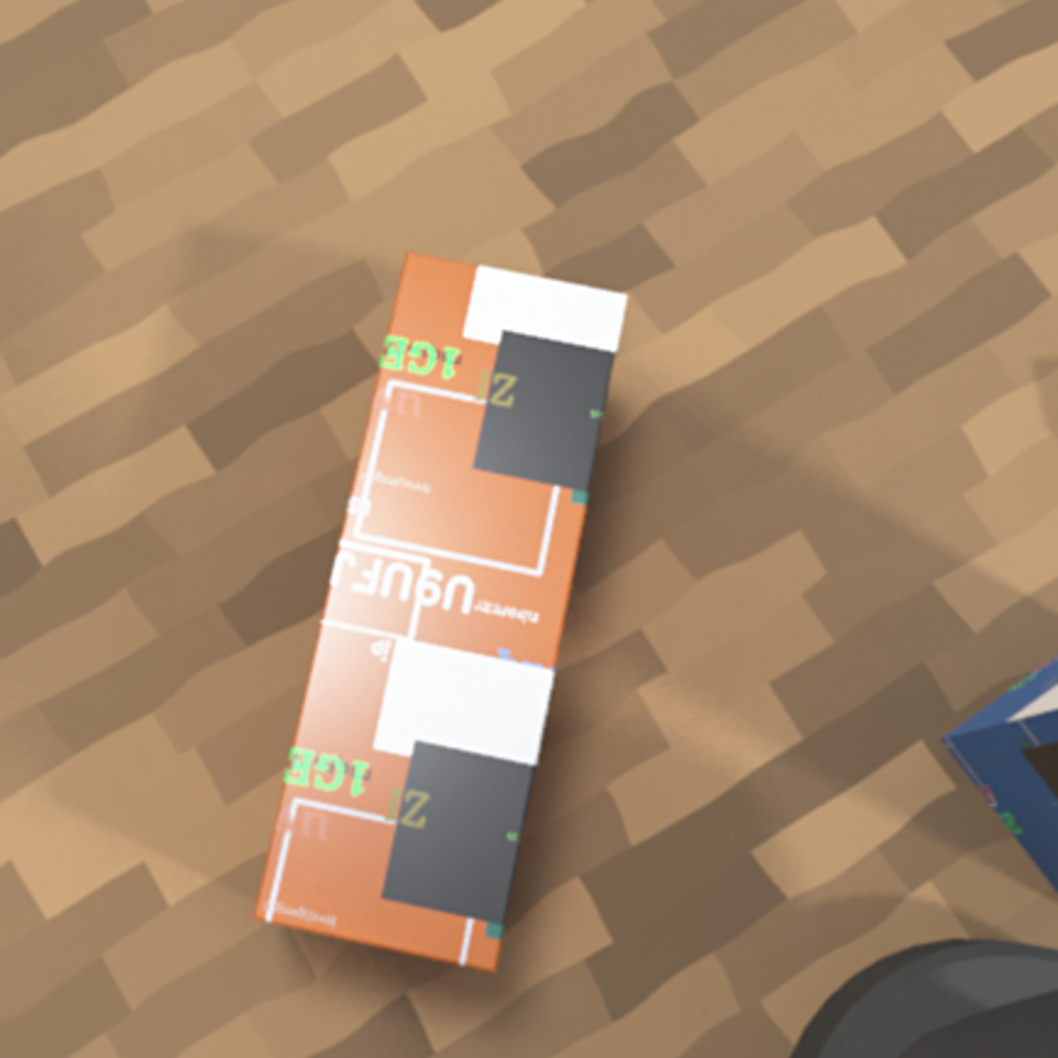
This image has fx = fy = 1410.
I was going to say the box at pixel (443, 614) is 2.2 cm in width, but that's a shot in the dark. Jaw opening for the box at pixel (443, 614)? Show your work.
Depth ≈ 41.4 cm
Edges: (332, 588), (559, 633)
Apparent size = √((559 − 332)² + (633 − 588)²) = 231 px
True size = depth × apparent size / focal length = 41.4 × 231 / 1410 = 6.8 cm
